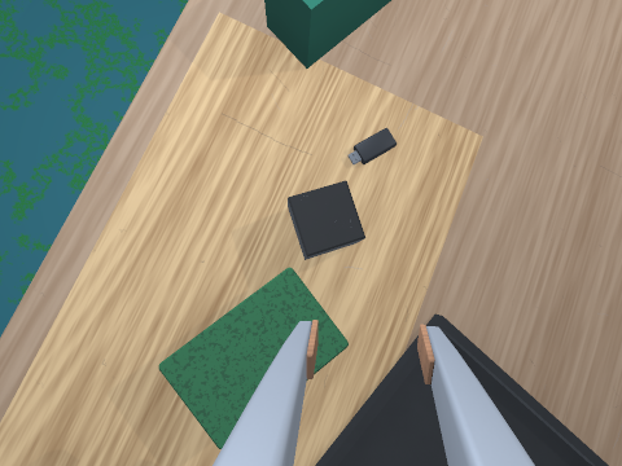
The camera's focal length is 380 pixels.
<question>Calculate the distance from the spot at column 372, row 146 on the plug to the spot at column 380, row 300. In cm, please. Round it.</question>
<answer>11 cm</answer>
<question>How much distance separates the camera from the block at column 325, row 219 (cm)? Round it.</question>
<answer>23 cm</answer>
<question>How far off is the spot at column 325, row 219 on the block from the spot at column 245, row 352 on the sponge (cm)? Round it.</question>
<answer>9 cm</answer>
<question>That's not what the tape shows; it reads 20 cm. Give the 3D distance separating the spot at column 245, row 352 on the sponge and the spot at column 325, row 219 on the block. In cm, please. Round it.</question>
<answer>20 cm</answer>
